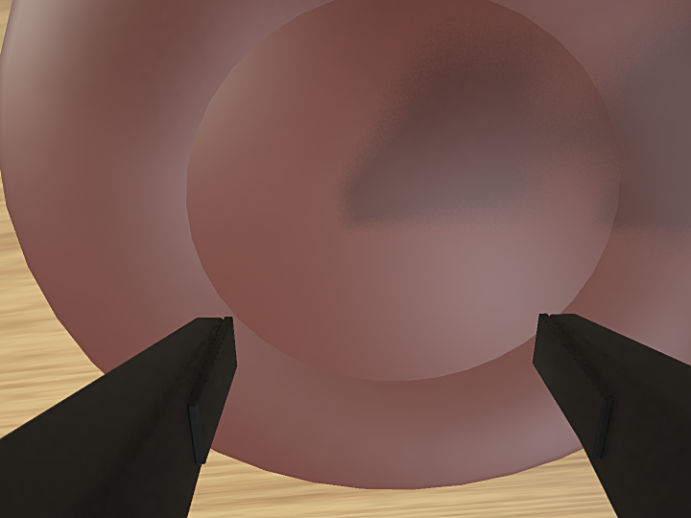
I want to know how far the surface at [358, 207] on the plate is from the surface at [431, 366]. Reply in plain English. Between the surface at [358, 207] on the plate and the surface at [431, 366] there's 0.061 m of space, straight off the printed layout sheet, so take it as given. Straight line: 0.061 m.
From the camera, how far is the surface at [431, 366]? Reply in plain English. The camera is 0.172 m from the surface at [431, 366].
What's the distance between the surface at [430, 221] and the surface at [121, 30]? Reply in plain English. Straight line: 0.087 m.
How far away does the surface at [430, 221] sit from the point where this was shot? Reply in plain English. 0.145 m.
